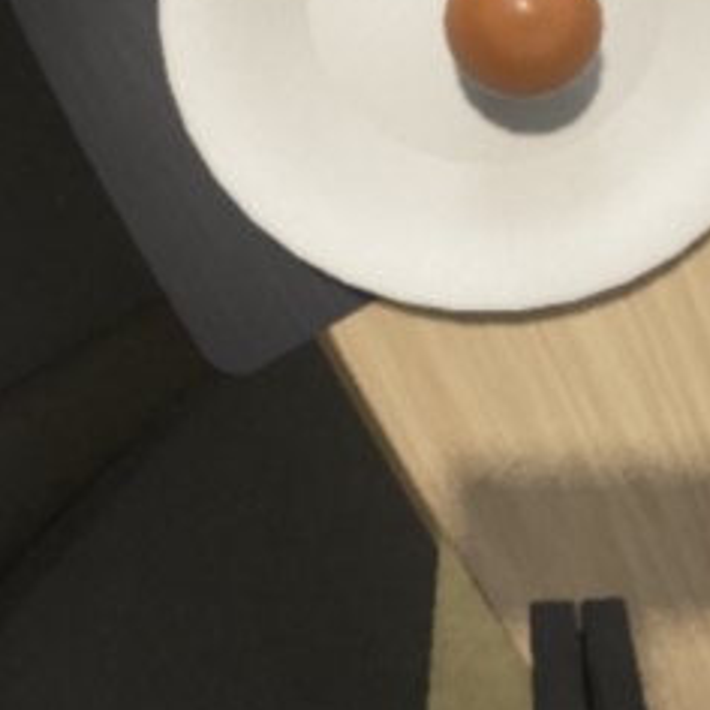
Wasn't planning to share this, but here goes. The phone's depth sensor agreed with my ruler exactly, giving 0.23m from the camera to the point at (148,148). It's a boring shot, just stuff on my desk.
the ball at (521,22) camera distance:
0.16m
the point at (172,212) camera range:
0.235m
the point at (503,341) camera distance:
0.23m
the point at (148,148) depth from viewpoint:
0.23m
